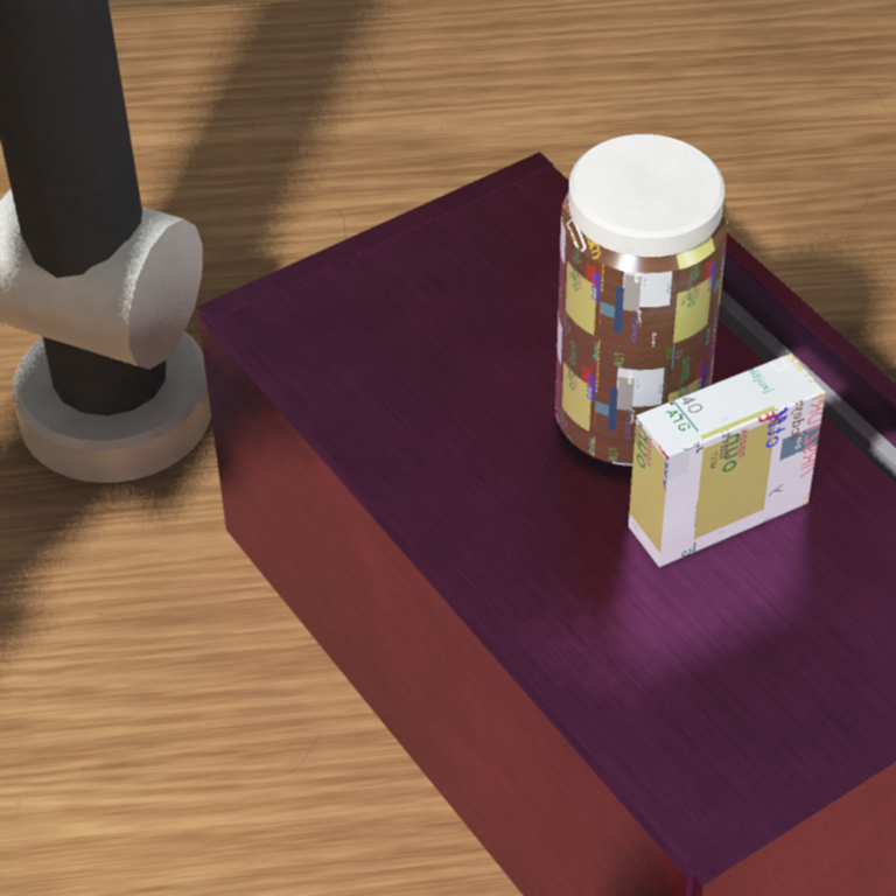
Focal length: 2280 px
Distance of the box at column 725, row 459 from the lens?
1.02m
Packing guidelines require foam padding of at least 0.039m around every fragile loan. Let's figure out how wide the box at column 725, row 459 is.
0.095m
